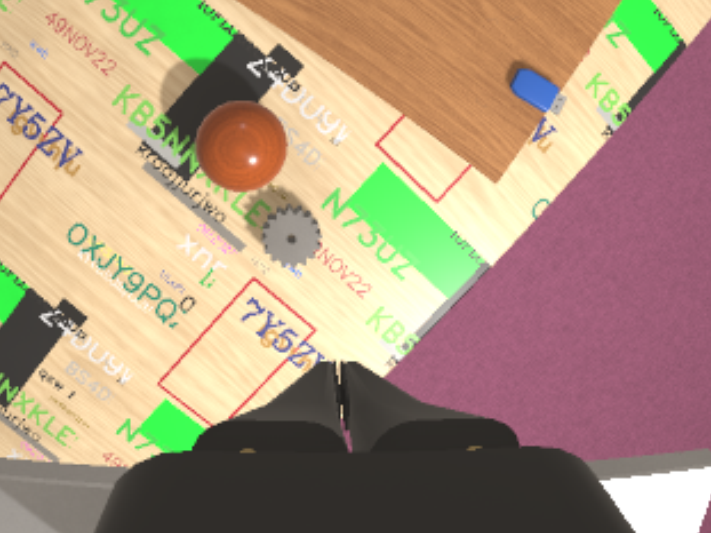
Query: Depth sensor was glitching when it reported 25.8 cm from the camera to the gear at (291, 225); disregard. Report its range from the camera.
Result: Its depth is about 41.5 cm.
